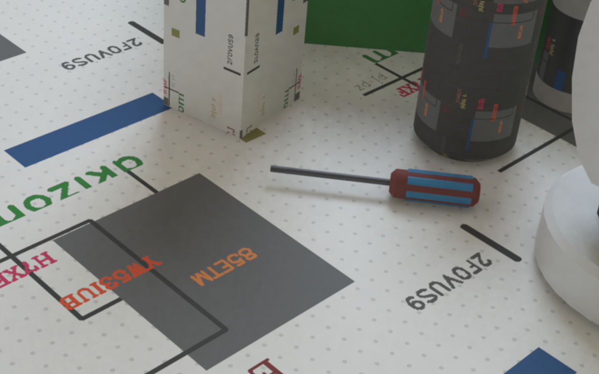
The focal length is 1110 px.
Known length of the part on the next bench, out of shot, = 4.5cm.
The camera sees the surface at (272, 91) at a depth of 73.1cm.
